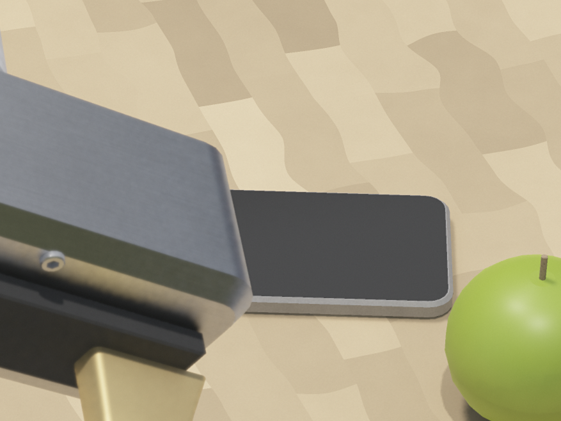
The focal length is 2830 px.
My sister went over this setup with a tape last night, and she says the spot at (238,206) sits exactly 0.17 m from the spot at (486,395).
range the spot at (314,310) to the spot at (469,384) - 0.1 m
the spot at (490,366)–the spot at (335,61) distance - 0.27 m
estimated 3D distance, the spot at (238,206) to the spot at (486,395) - 0.17 m
